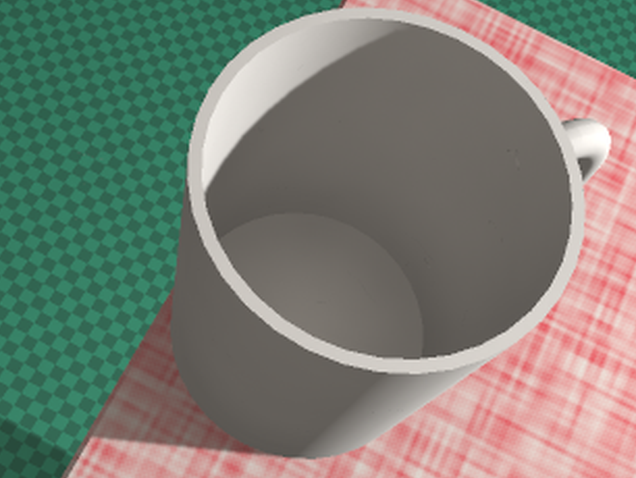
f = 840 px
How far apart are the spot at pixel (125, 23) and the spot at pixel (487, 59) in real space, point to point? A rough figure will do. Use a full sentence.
In the real scene, the spot at pixel (125, 23) and the spot at pixel (487, 59) are separated by 116 cm, point to point.
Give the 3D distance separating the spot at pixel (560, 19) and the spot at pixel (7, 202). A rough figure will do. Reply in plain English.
Straight-line distance, the spot at pixel (560, 19) to the spot at pixel (7, 202): 92 cm.
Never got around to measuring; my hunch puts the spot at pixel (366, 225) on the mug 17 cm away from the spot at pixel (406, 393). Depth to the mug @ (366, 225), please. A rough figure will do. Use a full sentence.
The z-distance from the camera to the mug @ (366, 225) is 29 cm.
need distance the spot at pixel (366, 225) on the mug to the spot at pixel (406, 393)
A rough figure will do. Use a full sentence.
Taking depth into account, the spot at pixel (366, 225) on the mug and the spot at pixel (406, 393) are 11 cm apart.
